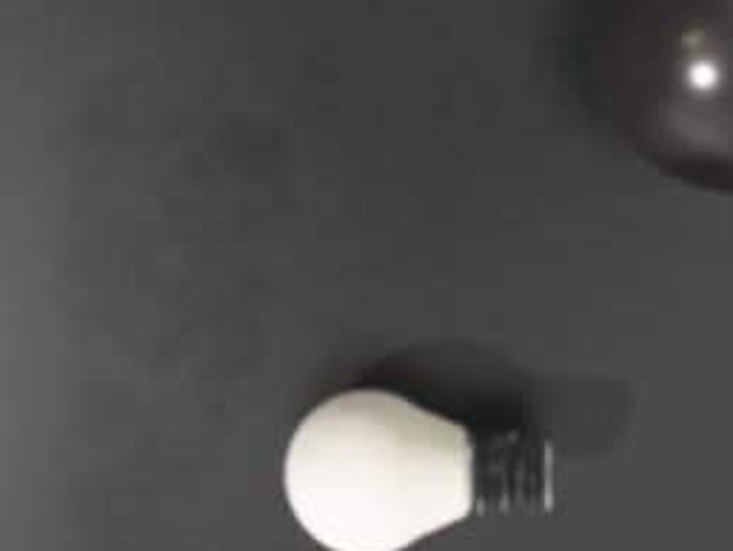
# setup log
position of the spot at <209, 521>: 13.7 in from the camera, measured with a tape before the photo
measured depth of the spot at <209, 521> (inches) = 13.7
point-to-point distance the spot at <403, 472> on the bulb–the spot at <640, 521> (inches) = 2.8
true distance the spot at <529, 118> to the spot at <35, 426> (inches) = 5.5
